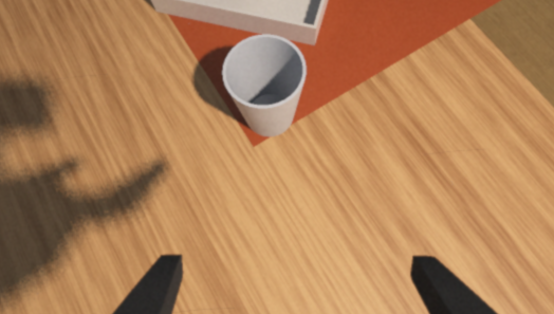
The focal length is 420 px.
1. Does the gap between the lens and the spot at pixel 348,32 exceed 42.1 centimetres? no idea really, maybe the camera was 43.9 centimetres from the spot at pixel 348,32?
Yes
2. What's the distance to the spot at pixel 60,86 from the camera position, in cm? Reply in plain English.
Around 51.8 centimetres.
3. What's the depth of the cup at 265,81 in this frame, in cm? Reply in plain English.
Its depth is about 47.7 centimetres.
